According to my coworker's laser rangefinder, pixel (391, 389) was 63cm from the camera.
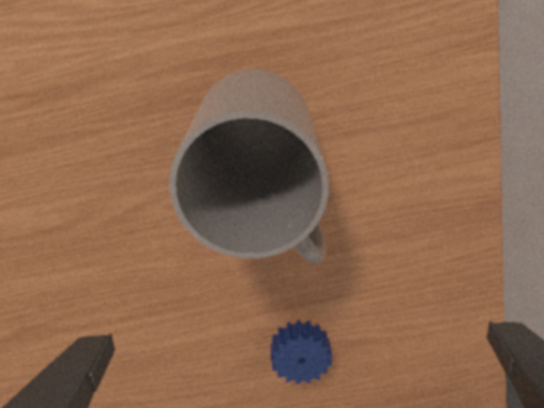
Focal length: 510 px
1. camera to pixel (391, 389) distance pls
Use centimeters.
63cm
